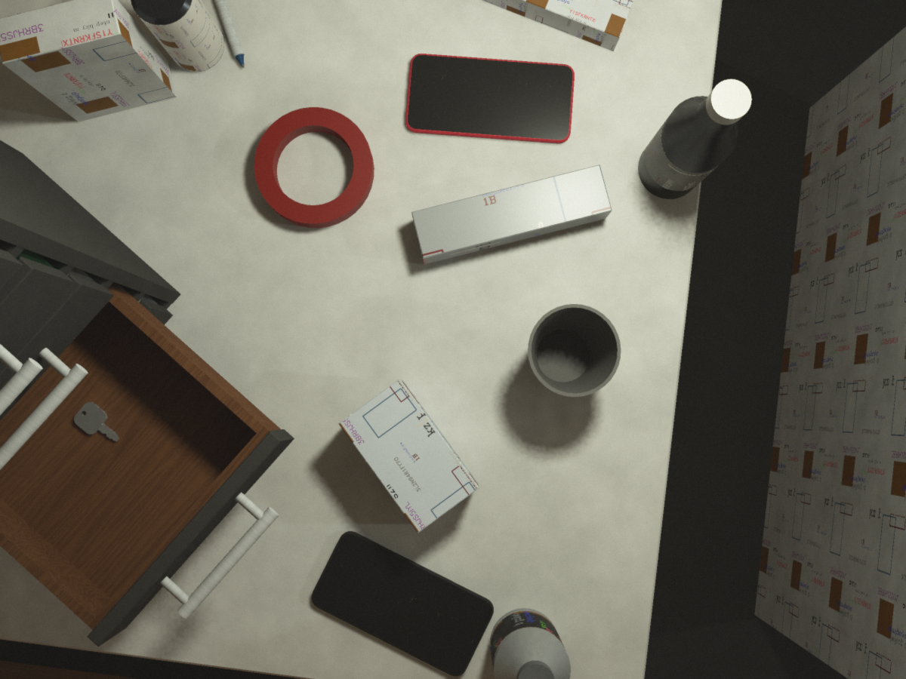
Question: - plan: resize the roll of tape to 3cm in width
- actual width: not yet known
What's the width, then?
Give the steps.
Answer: Depth ≈ 100.5 cm
Opposite edges: (262, 193), (367, 141)
Apparent span = √((367 − 262)² + (193 − 141)²) = 117 px
Focal length ≈ 1070 px
True span = depth × apparent span ÷ focal length = 100.5 × 117 ÷ 1070 = 11.0 cm
